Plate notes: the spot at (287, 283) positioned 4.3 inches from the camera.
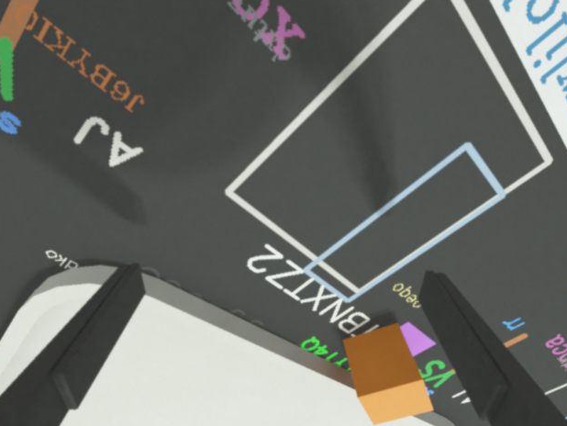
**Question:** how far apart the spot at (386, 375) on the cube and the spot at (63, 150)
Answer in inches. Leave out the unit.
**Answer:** 4.8

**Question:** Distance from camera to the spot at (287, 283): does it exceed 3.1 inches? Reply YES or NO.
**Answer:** YES.

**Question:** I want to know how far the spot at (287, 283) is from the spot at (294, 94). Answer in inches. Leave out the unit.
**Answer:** 2.5

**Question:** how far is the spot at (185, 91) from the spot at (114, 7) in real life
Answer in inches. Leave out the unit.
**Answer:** 0.8

